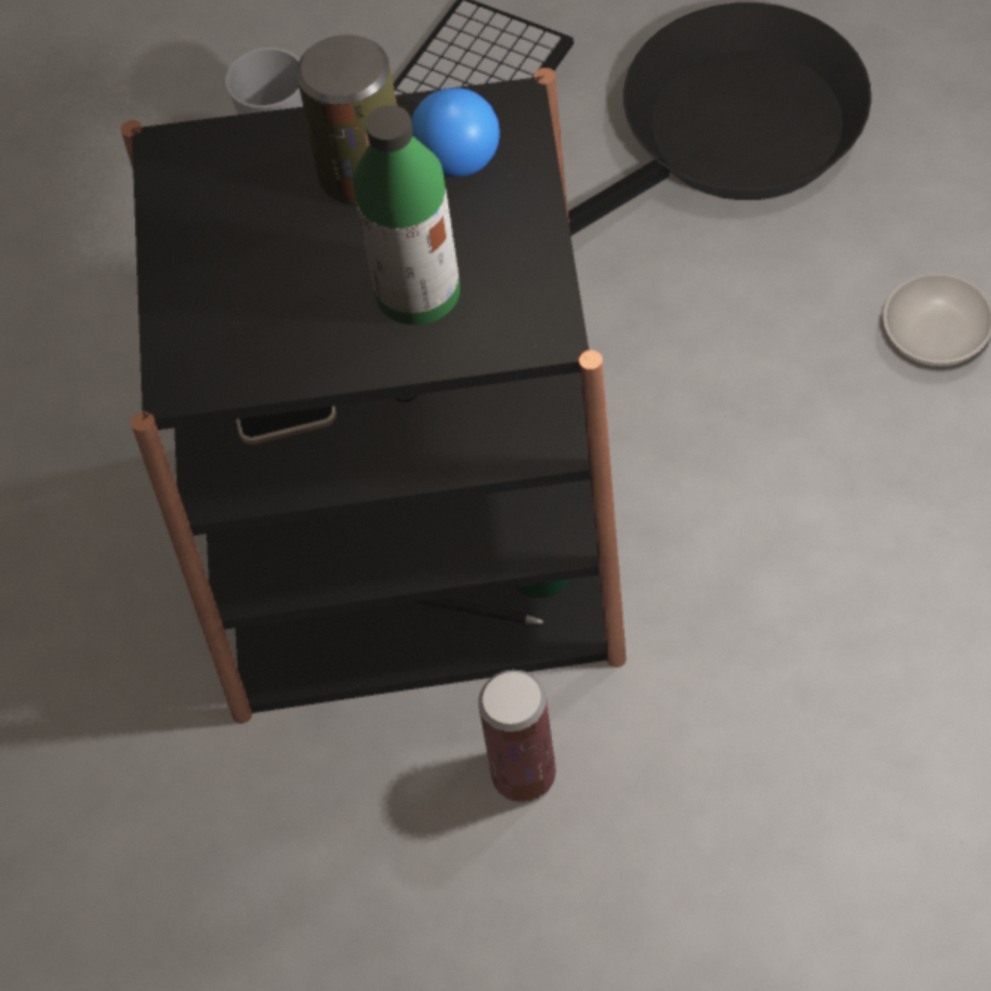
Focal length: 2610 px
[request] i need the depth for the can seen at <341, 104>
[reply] I'd say 1.83 metres.
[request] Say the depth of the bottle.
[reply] Roughly 1.77 metres.
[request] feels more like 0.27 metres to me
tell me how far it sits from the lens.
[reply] The bottle sits about 1.77 metres away.
